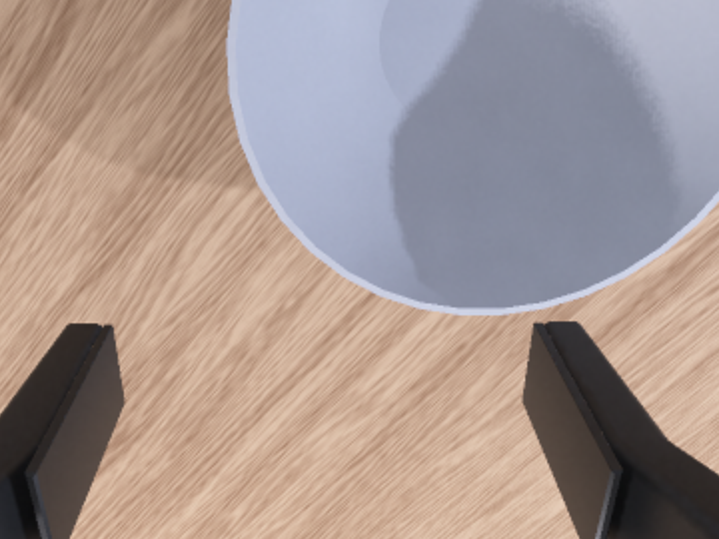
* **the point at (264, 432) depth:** 396 mm
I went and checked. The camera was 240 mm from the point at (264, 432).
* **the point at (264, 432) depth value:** 240 mm
